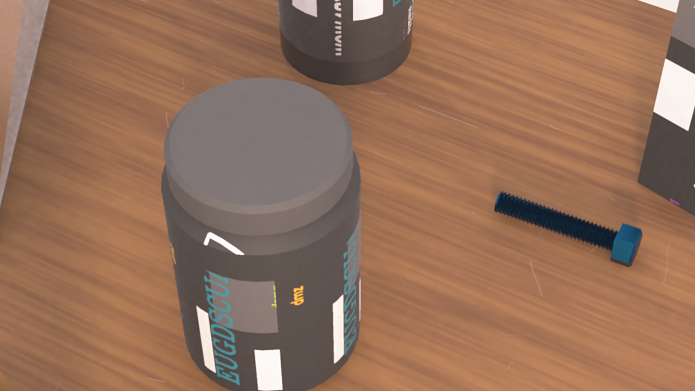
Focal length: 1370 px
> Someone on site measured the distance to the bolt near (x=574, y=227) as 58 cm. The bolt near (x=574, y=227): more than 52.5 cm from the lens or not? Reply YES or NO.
YES
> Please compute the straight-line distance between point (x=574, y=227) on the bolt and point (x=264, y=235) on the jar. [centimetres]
17.3
